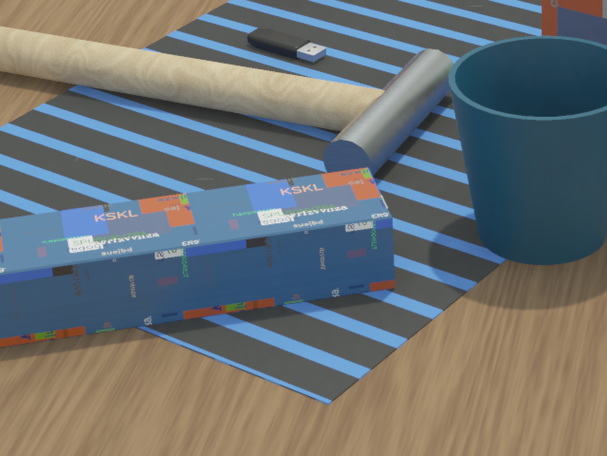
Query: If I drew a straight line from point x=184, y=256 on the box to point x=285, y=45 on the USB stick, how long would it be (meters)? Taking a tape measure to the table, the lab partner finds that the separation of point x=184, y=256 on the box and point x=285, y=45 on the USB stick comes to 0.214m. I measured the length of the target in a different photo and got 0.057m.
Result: Straight line: 0.214m.
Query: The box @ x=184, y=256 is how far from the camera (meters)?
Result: It's 0.68m away.
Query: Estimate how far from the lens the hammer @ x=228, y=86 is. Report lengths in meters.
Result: That's 0.817m.
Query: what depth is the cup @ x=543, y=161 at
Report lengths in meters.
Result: 0.682m from the camera.
